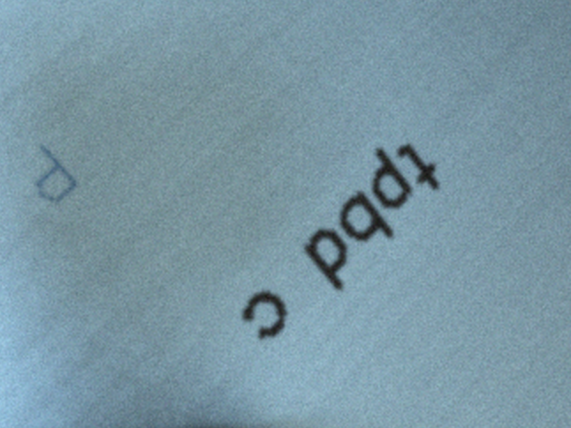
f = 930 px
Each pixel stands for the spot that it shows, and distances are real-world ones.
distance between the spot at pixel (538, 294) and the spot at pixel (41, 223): 7.3 cm.
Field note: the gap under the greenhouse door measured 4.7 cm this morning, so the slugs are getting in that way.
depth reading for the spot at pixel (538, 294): 13.8 cm.
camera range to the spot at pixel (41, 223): 10.8 cm.
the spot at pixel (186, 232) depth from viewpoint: 11.6 cm.
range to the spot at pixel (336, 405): 12.4 cm.
